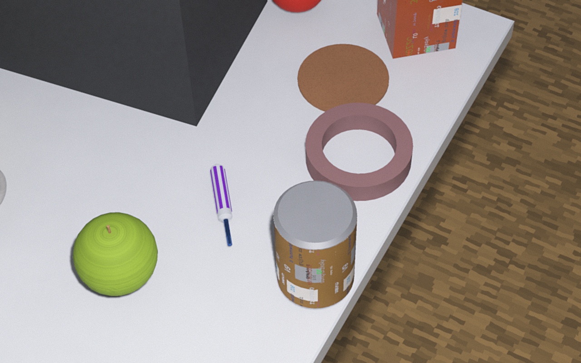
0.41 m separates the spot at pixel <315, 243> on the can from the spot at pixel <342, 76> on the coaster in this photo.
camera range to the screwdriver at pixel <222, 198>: 1.494 m
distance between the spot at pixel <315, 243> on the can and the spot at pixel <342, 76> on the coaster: 0.41 m
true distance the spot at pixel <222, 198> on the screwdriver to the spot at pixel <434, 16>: 0.409 m
